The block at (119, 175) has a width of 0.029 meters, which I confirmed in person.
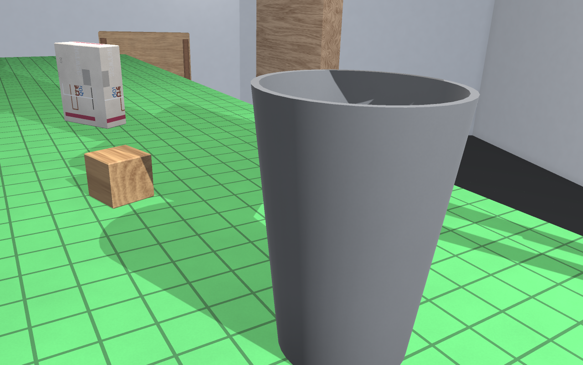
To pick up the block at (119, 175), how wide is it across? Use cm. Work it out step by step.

Real size = 2.9 cm (as stated)
There's nothing to calculate: the width is 2.9 cm.
